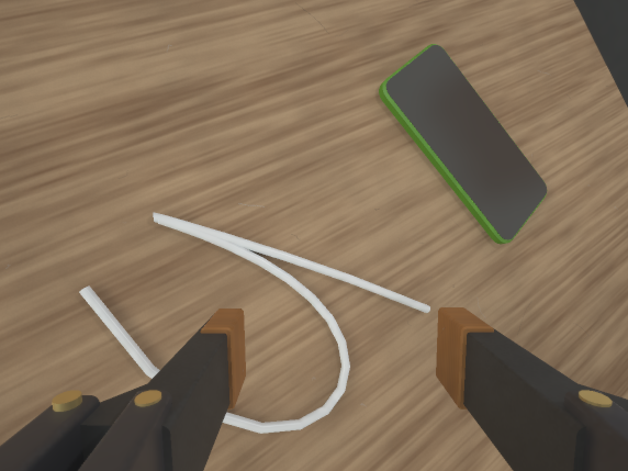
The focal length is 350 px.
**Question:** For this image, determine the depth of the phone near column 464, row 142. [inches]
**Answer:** 10.4 in

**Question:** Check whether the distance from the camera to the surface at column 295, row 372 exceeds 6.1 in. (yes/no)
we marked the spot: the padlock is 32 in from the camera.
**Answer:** yes

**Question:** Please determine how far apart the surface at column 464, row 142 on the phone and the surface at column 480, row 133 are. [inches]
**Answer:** 0.7 in

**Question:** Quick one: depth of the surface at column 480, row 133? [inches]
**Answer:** 10.7 in

